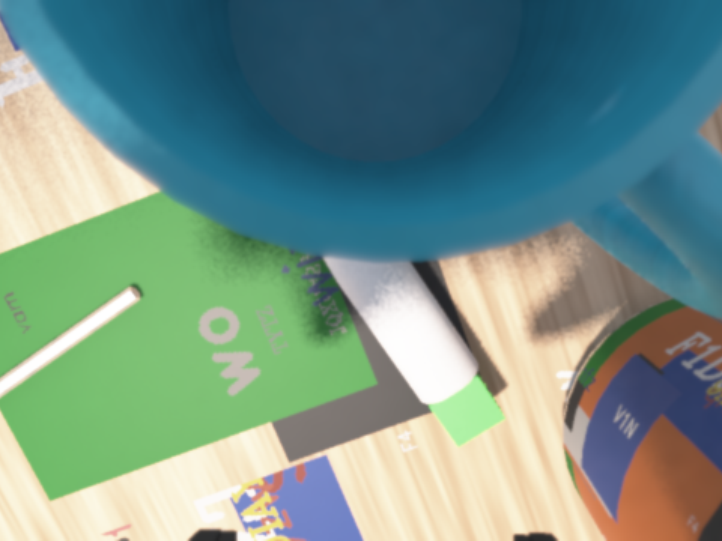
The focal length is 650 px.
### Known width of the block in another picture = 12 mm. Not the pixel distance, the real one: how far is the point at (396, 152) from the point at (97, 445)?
100 mm

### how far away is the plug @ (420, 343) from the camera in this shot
137 mm

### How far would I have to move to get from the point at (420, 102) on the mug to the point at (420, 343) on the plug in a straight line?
50 mm

